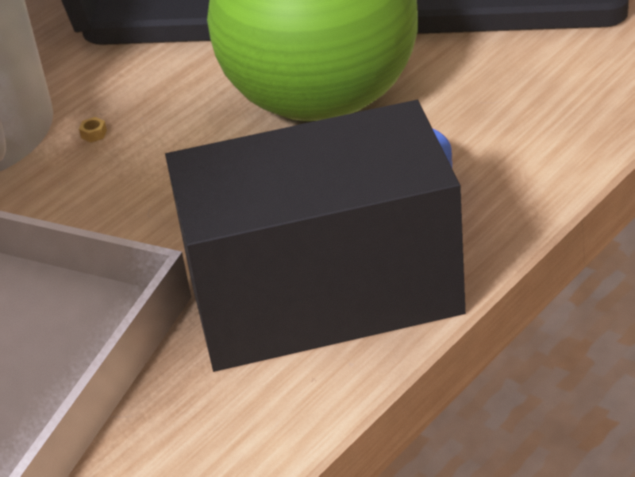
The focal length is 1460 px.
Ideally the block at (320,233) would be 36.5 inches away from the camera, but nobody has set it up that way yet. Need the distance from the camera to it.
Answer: ~18 inches.
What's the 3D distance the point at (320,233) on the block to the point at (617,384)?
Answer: ~46.2 inches.
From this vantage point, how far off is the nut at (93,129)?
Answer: ~23.2 inches.
